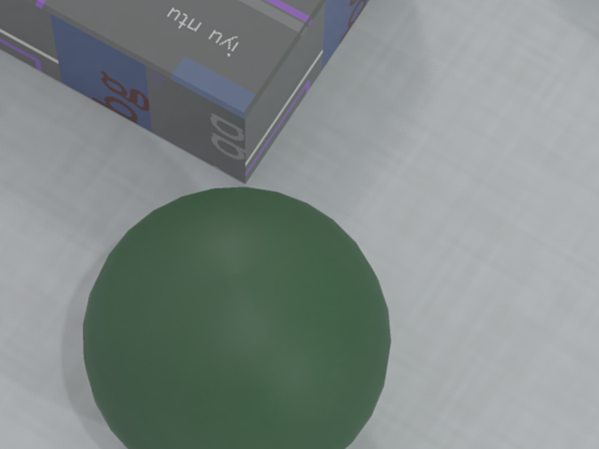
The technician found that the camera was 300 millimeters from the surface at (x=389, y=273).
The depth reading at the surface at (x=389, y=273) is 300 millimeters.
